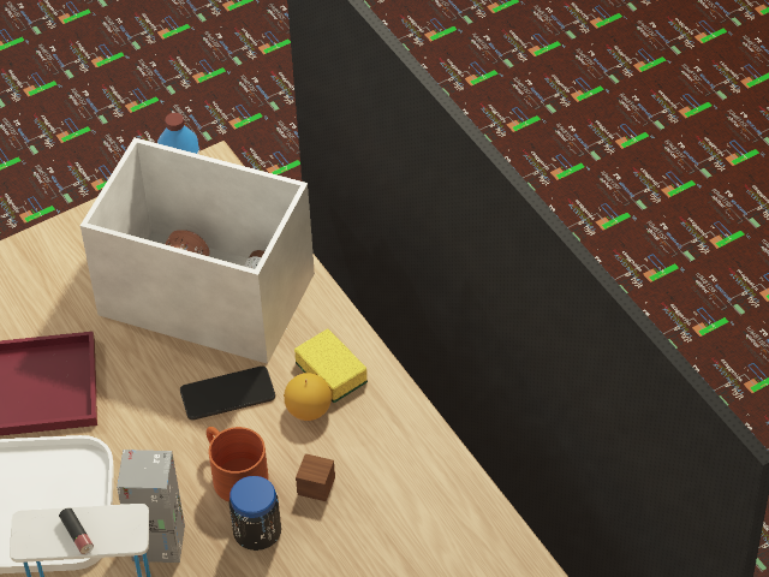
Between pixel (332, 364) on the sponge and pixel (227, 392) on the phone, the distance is 0.17m.
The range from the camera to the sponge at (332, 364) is 3.46m.
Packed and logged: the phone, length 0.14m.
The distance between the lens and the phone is 3.47m.
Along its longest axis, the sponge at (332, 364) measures 0.11m.
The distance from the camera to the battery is 3.06m.
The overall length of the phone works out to 0.14m.
